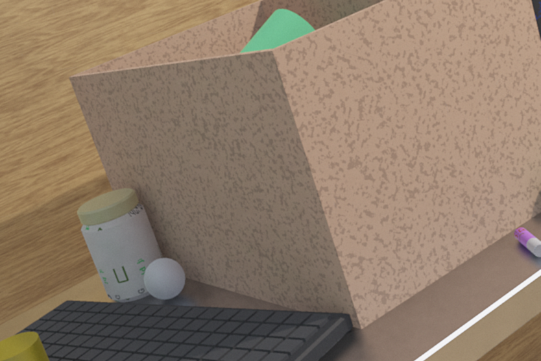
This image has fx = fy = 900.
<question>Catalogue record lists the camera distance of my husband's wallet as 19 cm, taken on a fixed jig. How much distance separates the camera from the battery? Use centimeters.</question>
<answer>70.7 cm</answer>
